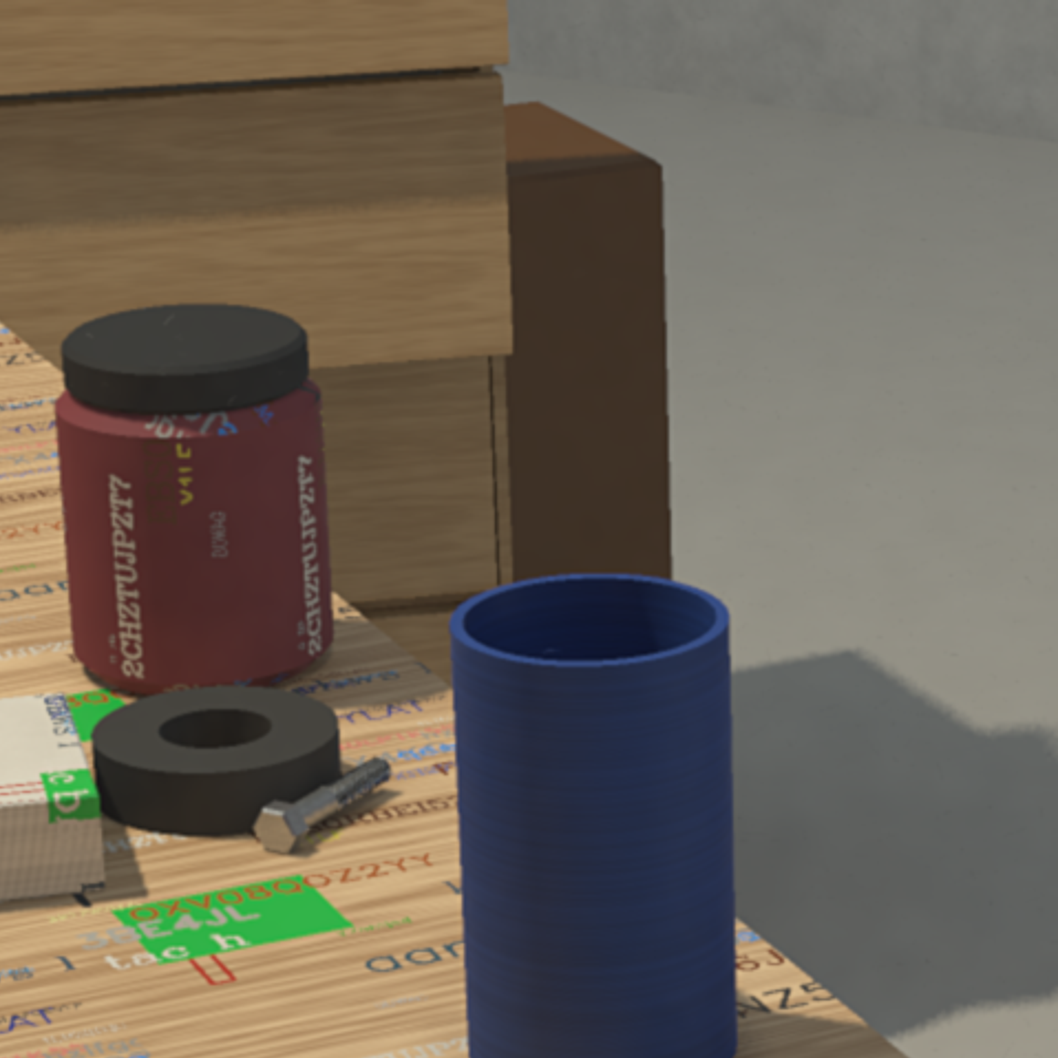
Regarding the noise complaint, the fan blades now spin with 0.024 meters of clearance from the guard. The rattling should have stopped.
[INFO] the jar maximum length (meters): 0.12
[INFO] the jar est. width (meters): 0.08
